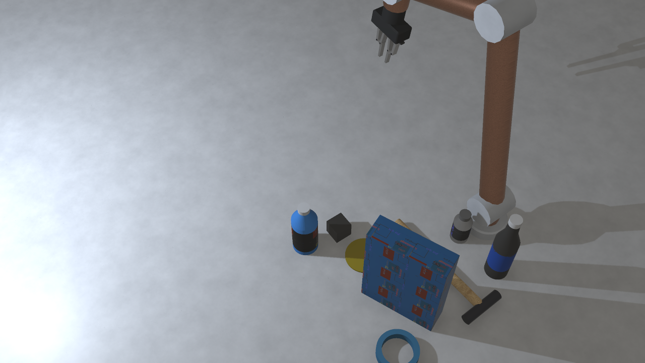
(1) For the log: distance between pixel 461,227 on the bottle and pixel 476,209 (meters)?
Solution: 0.06 m
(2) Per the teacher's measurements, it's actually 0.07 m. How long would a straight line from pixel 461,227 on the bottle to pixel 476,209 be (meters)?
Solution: 0.07 m
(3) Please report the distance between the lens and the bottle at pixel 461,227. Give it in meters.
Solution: 2.05 m
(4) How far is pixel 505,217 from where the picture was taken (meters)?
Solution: 2.13 m
